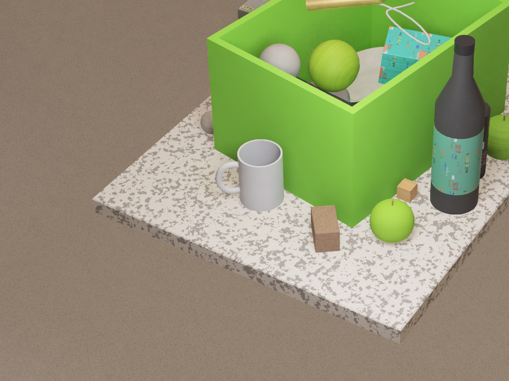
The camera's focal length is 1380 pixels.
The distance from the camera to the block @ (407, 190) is 2.16 metres.
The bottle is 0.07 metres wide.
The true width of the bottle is 0.07 metres.
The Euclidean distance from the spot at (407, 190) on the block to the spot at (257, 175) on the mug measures 0.22 metres.
